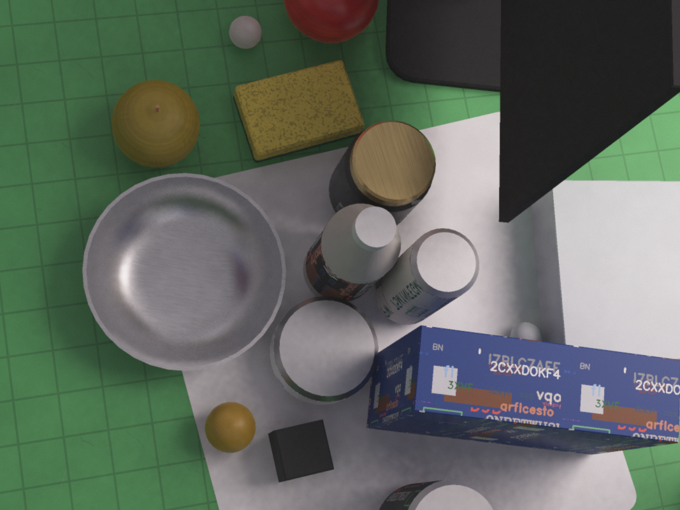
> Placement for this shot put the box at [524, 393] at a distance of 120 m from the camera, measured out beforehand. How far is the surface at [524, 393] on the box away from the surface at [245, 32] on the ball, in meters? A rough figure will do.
The distance is about 0.39 m.
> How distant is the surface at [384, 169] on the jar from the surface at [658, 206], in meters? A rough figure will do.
The distance is about 0.25 m.
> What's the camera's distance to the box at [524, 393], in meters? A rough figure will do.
I think there's been a mix-up: it looks like 0.83 m, not 120 m.
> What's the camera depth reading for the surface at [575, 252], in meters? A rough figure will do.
About 0.98 m from the camera.
